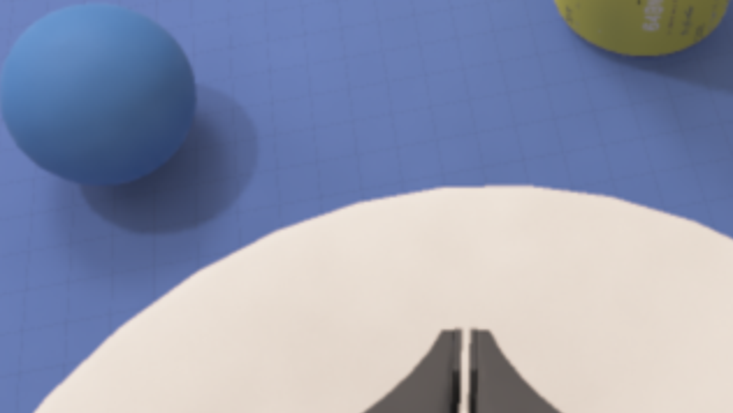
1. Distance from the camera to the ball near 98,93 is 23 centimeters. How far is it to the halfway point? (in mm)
115 mm
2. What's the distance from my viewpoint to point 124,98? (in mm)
232 mm
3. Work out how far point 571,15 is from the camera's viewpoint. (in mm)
255 mm
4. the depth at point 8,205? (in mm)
271 mm
